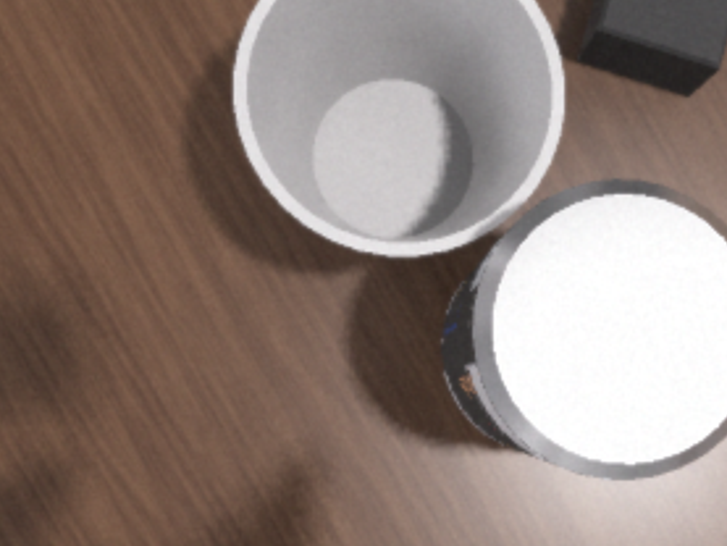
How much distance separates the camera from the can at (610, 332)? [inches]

10.5 in.

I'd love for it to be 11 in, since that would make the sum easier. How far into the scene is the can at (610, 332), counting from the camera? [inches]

10.5 in.

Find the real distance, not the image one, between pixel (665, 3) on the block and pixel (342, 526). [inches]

7.2 in.

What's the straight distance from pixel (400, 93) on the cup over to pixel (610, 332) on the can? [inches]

5.8 in.

